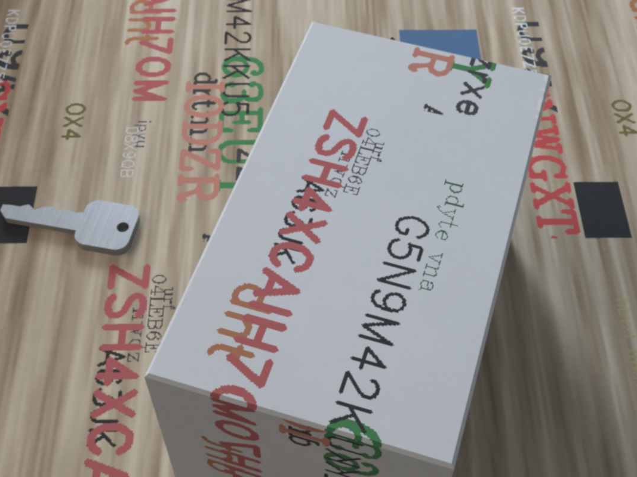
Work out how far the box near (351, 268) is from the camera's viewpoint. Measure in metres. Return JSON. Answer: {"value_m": 0.219}
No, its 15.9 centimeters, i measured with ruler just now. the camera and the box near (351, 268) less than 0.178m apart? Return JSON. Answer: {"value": true}
